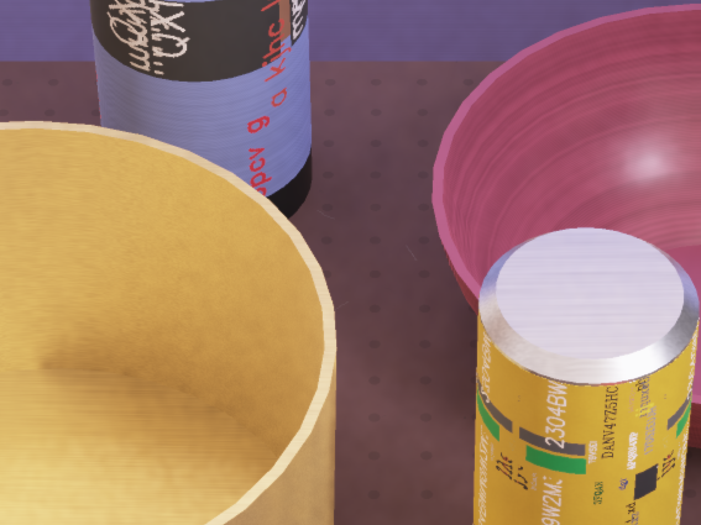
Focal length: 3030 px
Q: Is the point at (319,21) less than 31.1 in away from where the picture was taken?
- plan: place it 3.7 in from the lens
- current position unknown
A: nope
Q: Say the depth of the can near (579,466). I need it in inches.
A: 28.6
